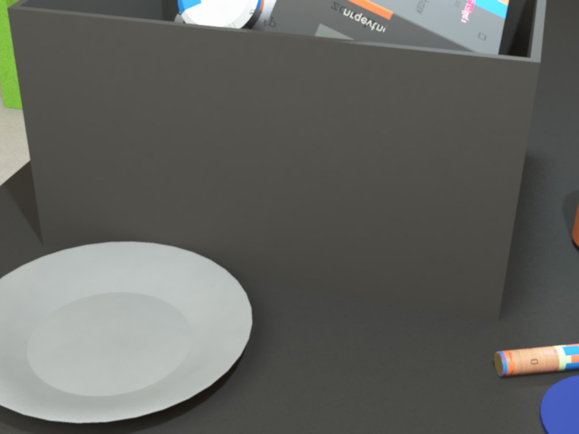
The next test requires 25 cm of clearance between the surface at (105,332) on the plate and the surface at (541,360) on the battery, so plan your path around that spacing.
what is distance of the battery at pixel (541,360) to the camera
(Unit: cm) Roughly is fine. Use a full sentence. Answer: In camera coordinates, the battery at pixel (541,360) has a depth of 68 cm.
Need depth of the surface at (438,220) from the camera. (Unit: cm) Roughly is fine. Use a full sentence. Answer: The camera is separated from the surface at (438,220) by 71 cm.
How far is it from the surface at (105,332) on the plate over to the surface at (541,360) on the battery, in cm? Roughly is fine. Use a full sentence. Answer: The surface at (105,332) on the plate and the surface at (541,360) on the battery are 33 cm apart.
